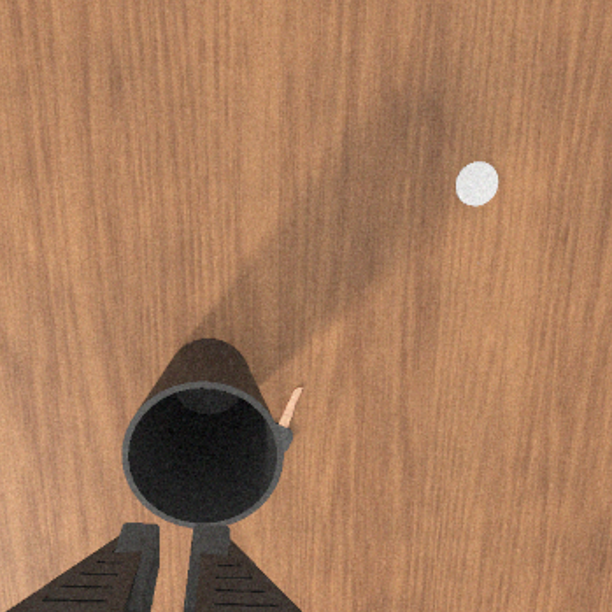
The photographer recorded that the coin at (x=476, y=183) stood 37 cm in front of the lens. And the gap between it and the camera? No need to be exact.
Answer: 37 cm
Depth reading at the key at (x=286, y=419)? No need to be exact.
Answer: 39 cm
